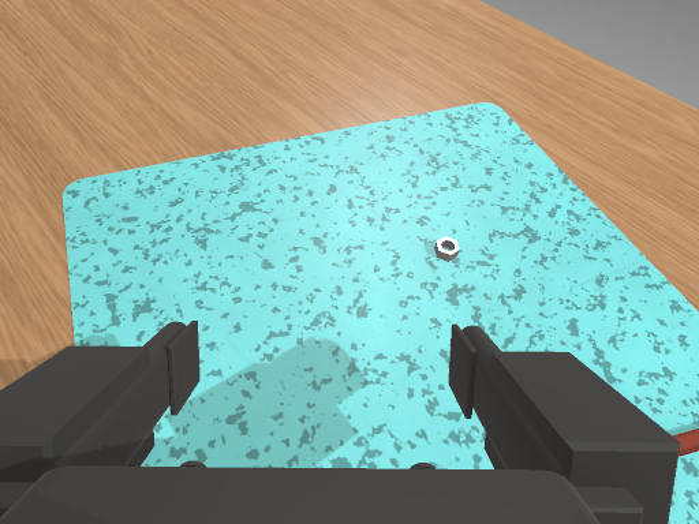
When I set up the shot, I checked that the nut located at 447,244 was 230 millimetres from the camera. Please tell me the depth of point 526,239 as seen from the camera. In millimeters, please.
239

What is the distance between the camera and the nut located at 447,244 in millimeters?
230

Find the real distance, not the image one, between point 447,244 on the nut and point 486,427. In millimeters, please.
121

